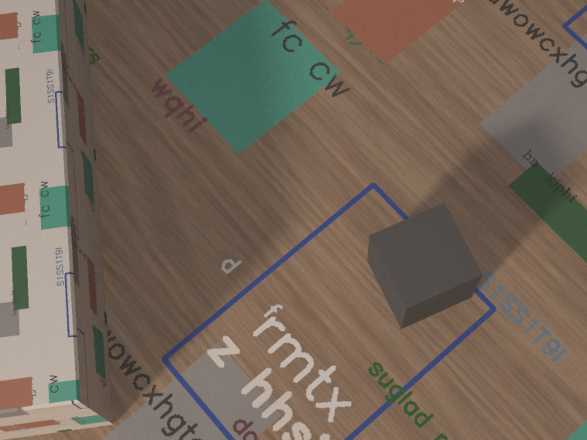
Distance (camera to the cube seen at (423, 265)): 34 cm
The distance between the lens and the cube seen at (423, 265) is 34 cm.
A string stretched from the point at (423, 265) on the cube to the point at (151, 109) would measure 13.3 cm.
